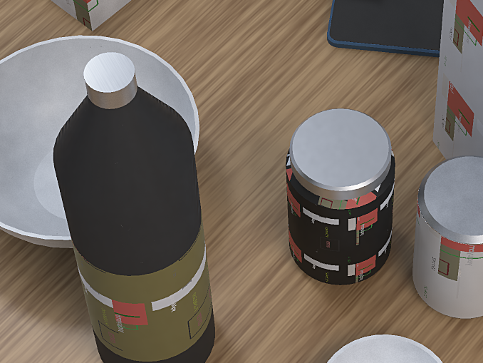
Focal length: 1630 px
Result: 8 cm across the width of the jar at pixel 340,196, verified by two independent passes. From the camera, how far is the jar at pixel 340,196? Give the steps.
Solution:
Real size ≈ 8.0 cm (from the question)
Endpoints: (287, 196), (393, 196)
Size in pixels = 393 − 287 = 106 px
Distance = focal length × real size ÷ size in pixels = 1630 × 8.0 ÷ 106 = 123.0 cm
